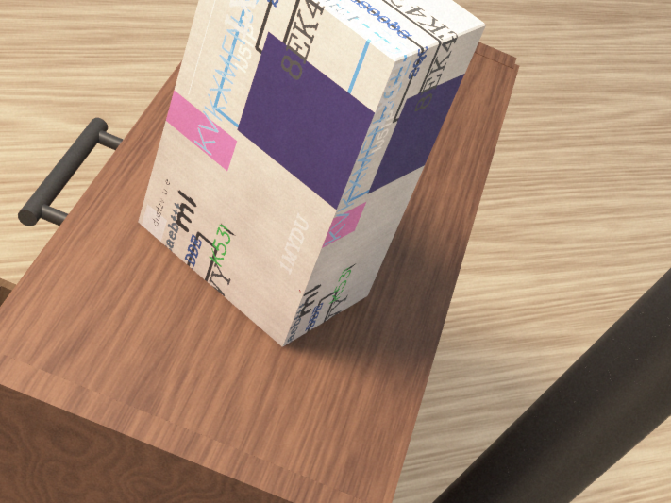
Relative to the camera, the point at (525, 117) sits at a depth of 1717 millimeters.
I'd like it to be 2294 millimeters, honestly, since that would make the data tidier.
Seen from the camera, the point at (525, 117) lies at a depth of 1717 millimeters.
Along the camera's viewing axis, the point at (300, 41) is 543 millimeters out.
